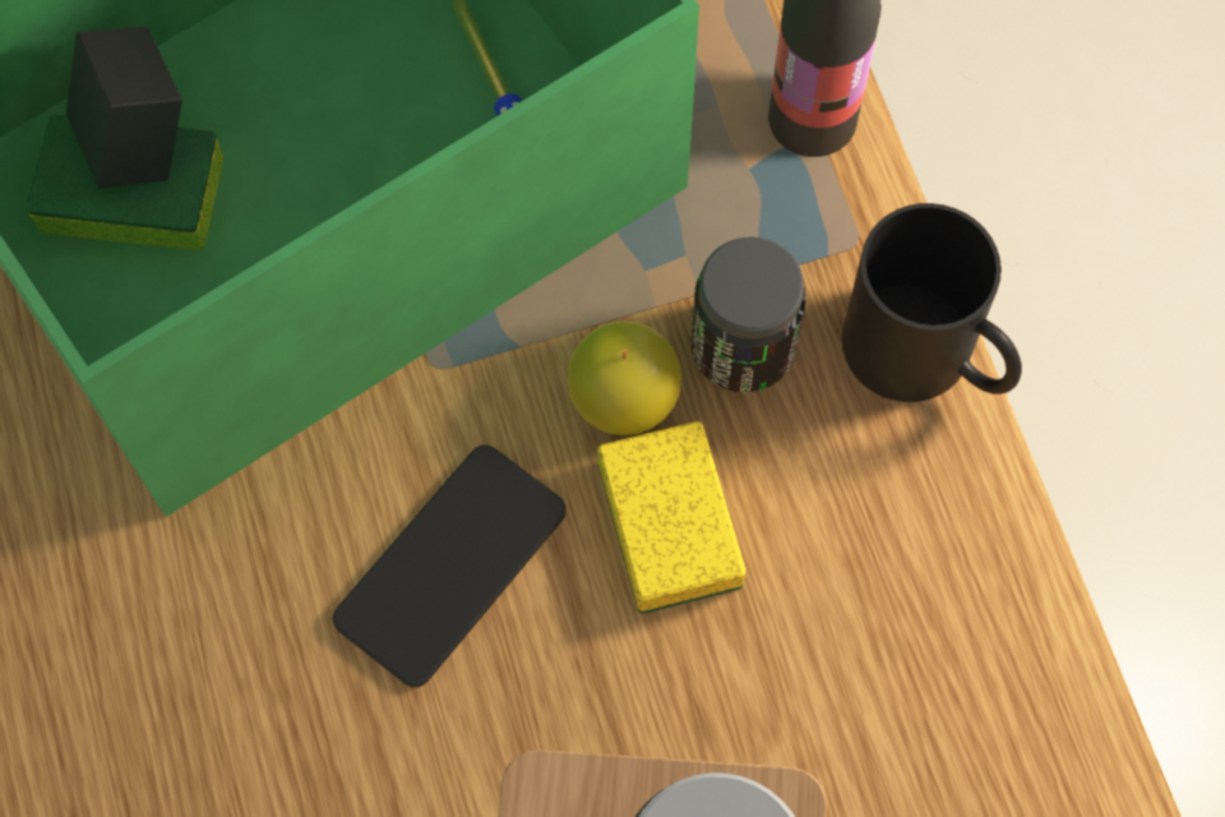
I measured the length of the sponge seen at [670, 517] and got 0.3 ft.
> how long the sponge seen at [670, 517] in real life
0.3 ft
